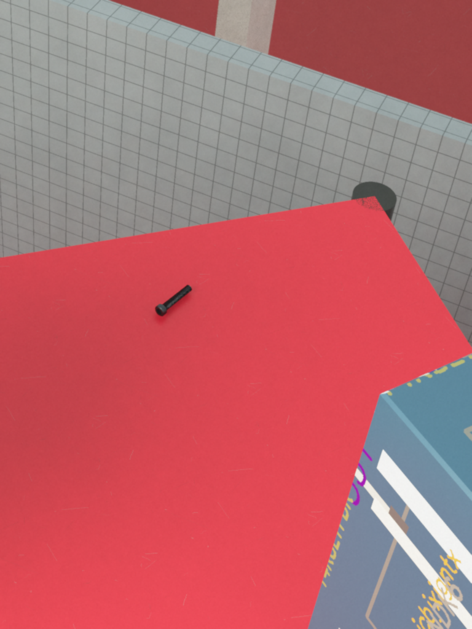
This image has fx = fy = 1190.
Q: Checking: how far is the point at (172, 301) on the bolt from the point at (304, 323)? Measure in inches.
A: 2.1 inches
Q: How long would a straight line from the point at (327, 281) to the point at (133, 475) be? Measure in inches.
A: 4.9 inches
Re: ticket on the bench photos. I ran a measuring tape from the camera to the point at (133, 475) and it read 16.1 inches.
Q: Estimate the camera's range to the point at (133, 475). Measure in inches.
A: 16.1 inches
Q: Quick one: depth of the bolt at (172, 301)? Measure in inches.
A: 18.2 inches
